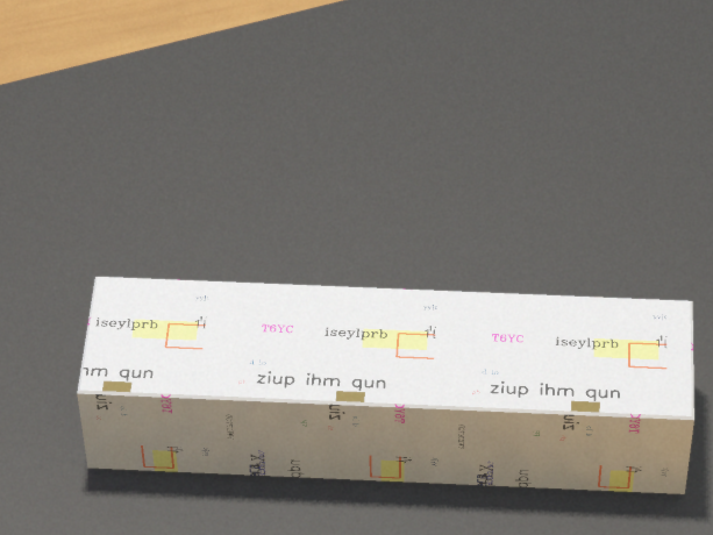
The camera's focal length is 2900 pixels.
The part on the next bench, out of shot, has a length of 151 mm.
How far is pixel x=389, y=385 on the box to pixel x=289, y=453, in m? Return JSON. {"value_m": 0.041}
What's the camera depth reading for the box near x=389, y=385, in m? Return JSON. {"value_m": 0.879}
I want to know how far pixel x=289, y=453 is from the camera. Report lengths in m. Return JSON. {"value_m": 0.897}
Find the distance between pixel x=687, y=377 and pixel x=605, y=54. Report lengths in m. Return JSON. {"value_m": 0.179}
